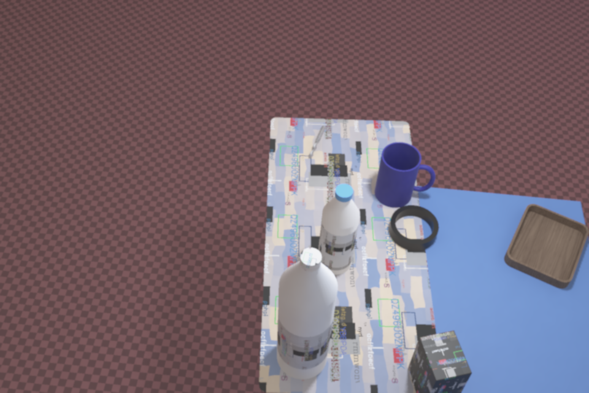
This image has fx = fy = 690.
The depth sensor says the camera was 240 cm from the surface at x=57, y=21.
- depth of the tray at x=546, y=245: 101 cm
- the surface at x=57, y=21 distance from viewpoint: 240 cm
